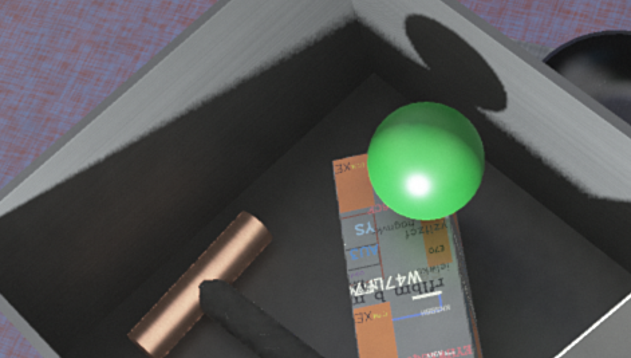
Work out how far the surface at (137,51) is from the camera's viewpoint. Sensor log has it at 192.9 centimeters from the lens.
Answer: 192.9 centimeters.
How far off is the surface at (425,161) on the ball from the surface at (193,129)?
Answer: 17.7 centimeters.
